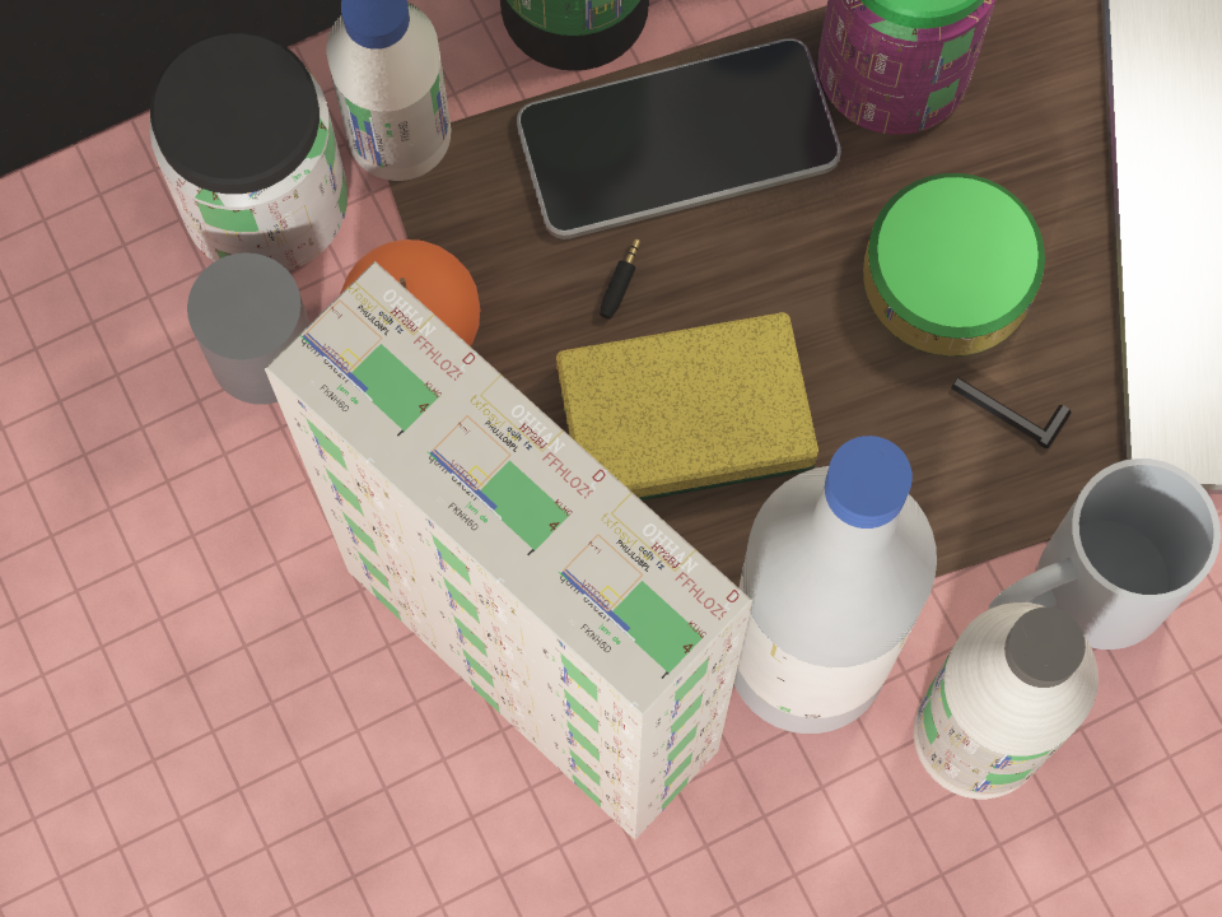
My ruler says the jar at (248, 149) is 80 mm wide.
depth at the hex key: 1218 mm
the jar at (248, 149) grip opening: 80 mm
